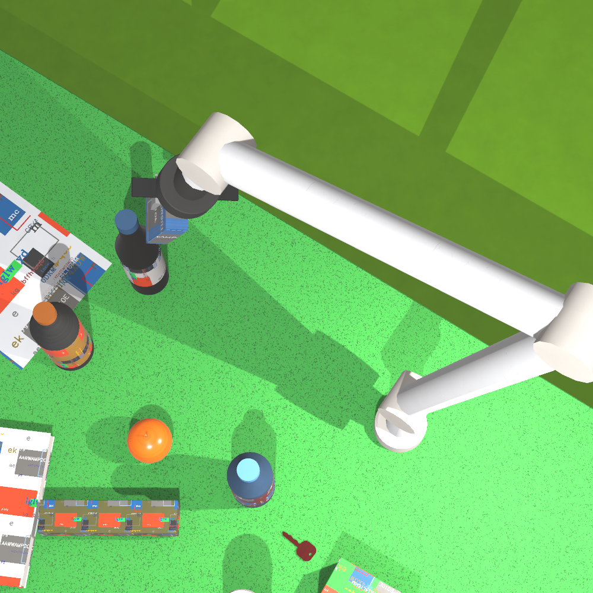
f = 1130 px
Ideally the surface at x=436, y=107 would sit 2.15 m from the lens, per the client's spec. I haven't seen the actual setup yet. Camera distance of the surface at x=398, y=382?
1.47 m
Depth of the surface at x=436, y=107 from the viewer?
2.85 m
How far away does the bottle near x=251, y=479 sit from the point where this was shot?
1.48 m
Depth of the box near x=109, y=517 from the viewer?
1.57 m
